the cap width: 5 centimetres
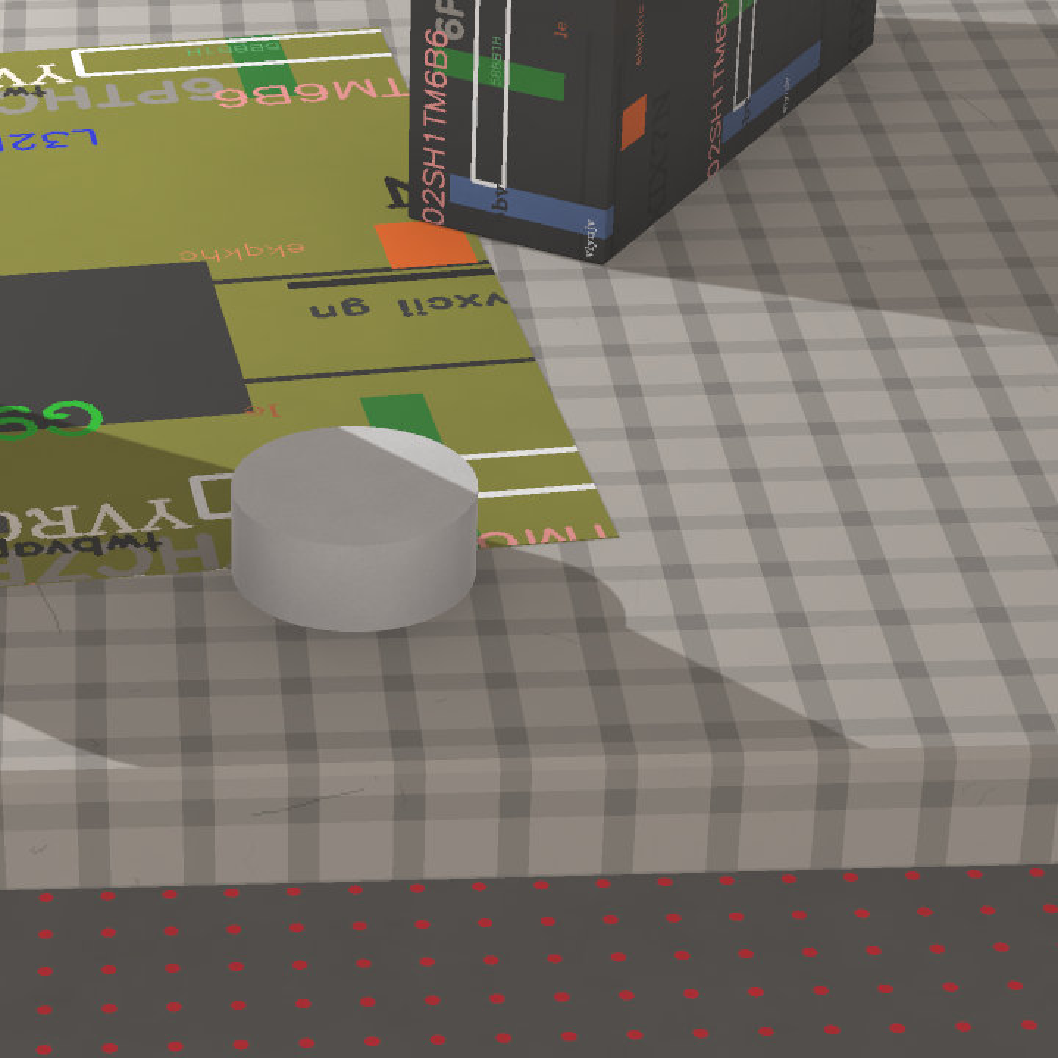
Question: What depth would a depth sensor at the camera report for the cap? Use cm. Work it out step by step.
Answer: Real size = 5.0 cm (as stated)
Edges: (231, 528), (476, 528)
Size in pixels = 476 - 231 = 245 px
Focal length ≈ 3760 px
Depth = focal length * real size / size in pixels = 3760 * 5.0 / 245 = 76.7 cm
